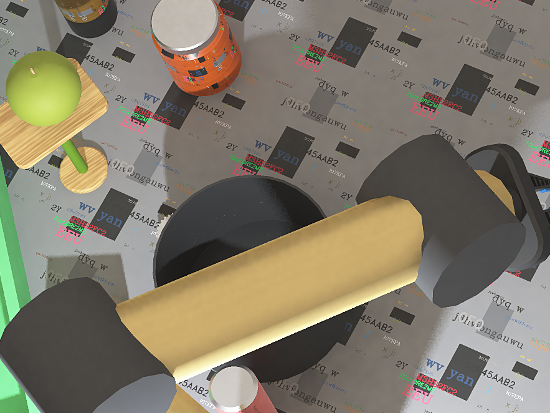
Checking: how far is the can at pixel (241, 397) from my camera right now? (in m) 2.86 meters
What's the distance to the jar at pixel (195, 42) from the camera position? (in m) 3.05 meters
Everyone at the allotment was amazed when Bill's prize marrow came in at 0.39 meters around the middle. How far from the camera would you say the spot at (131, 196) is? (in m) 3.13 meters
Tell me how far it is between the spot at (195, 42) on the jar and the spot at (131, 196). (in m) 0.2 meters
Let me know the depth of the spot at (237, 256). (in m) 2.37 meters
